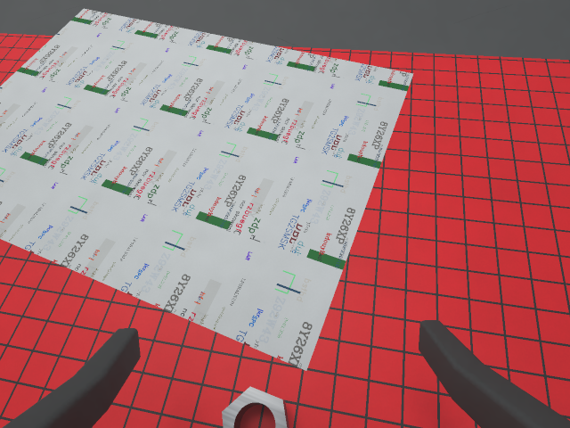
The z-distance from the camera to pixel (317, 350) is 178 millimeters.
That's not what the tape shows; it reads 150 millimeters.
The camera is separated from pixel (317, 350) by 150 millimeters.
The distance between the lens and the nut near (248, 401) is 132 millimeters.
